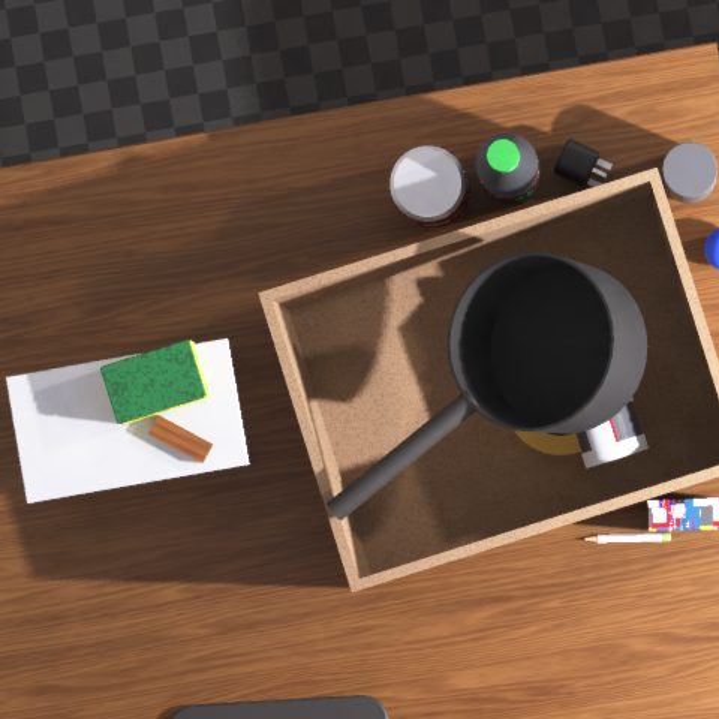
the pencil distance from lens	3.76 m
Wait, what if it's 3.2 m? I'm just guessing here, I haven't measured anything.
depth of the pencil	3.76 m
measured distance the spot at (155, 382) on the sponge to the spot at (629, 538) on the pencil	0.51 m
